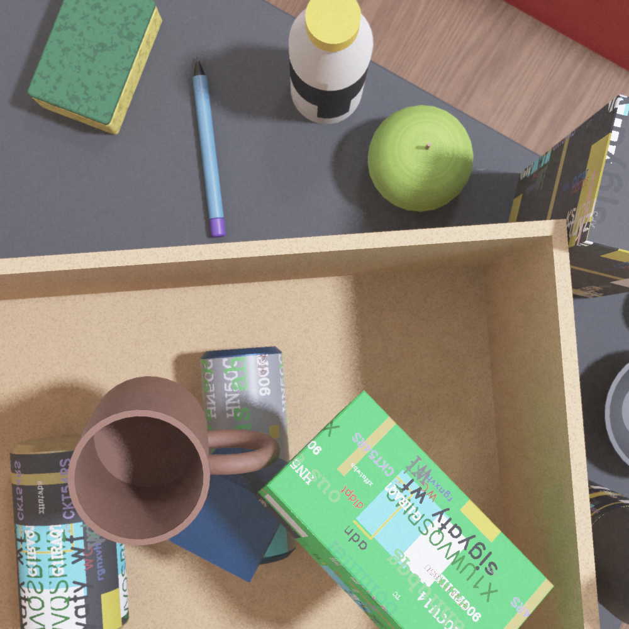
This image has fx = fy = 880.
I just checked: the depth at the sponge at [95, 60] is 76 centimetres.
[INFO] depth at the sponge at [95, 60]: 76 centimetres
